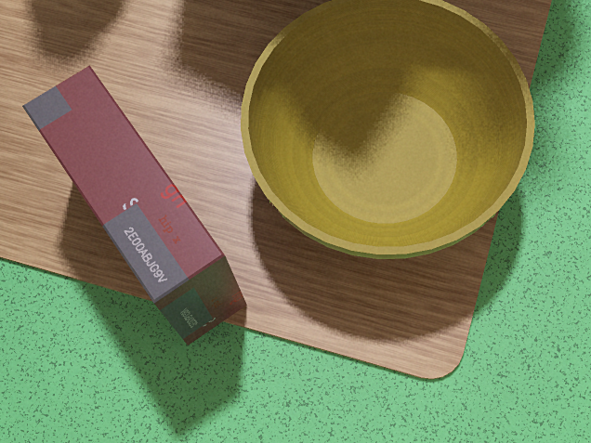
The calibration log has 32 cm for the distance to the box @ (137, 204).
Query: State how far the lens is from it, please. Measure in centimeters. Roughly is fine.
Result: 32 cm.
